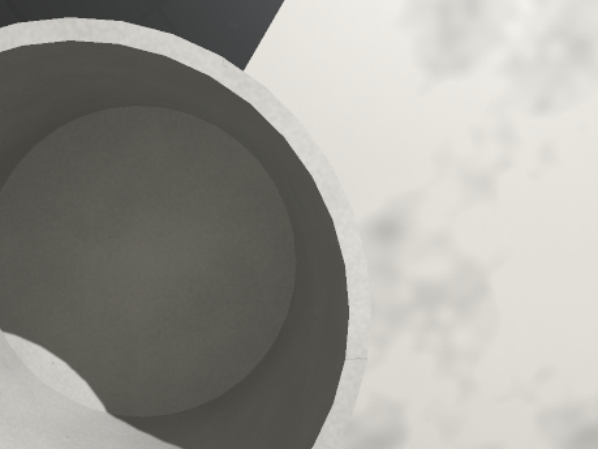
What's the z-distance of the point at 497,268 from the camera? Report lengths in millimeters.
180 millimetres

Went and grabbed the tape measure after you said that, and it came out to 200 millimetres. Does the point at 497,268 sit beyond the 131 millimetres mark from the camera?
yes

